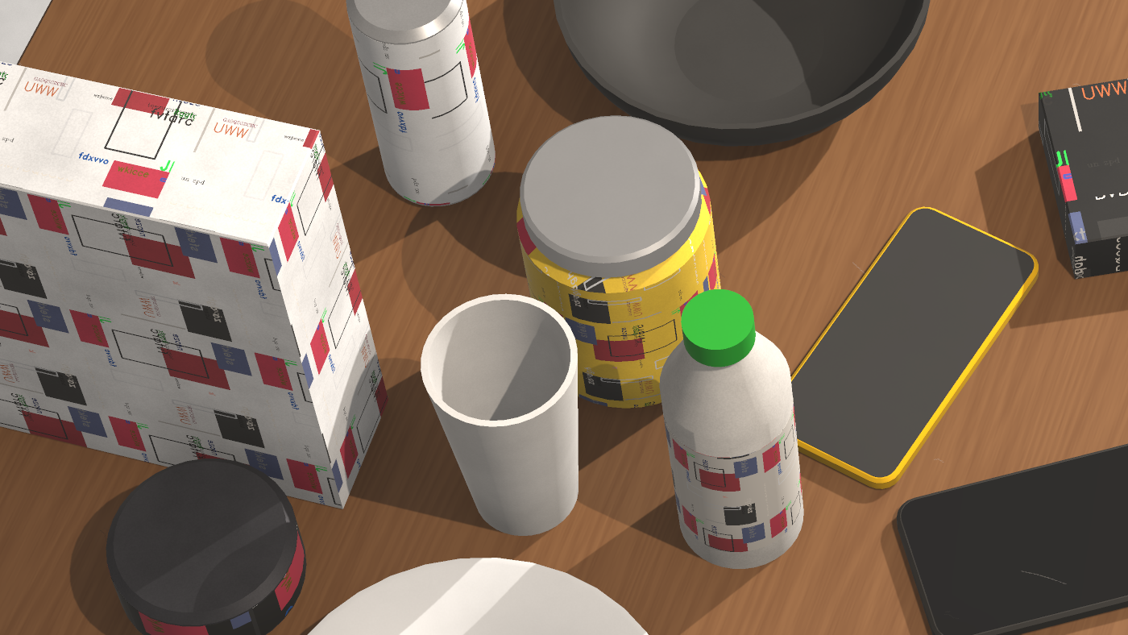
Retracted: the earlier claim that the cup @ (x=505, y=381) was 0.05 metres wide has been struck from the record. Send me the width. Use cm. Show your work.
Depth ≈ 169.5 cm
Edge pixels: (437, 415), (577, 414)
Size in the image = sqrt((577 - 437)^2 + (415 - 414)^2) = 140 px
Focal length ≈ 3980 px
Real size = depth * size in the image / focal length = 169.5 * 140 / 3980 = 6.0 cm
